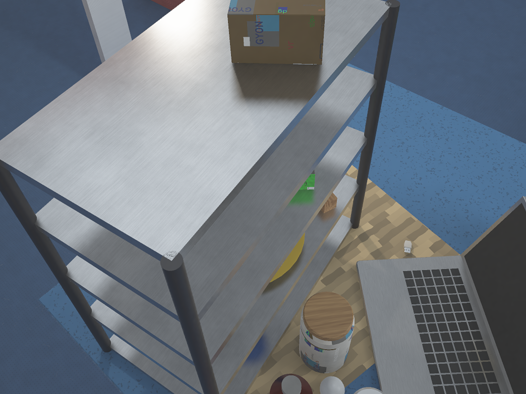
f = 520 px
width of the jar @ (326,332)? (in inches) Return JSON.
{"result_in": 3.3}

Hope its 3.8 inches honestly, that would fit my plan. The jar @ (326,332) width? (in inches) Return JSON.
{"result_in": 3.3}

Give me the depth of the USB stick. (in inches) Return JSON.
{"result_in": 43.1}

